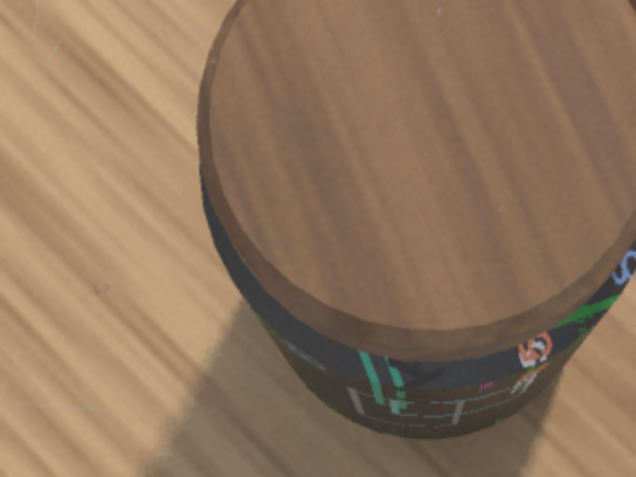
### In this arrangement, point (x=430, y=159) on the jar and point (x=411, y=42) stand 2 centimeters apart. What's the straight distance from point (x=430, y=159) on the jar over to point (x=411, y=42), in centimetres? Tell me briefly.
A string stretched from point (x=430, y=159) on the jar to point (x=411, y=42) would measure 2 centimeters.

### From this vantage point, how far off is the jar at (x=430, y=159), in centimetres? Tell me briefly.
Measured from the camera, the jar at (x=430, y=159) is 19.9 centimeters away.

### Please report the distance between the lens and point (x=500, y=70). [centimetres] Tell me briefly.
Along the camera's viewing axis, point (x=500, y=70) is 20.2 centimeters out.

